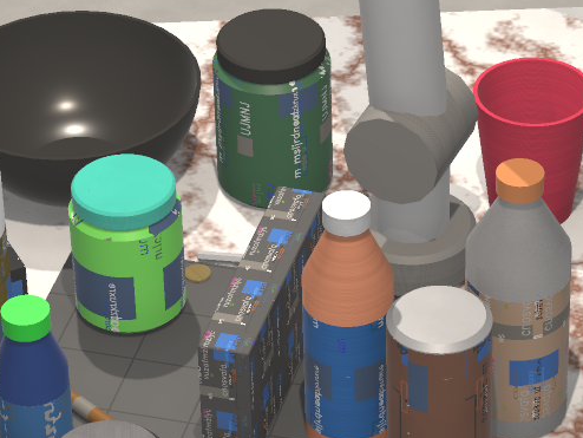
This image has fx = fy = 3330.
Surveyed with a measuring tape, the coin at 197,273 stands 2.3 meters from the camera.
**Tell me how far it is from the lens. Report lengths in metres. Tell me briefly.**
That's 2.3 meters.

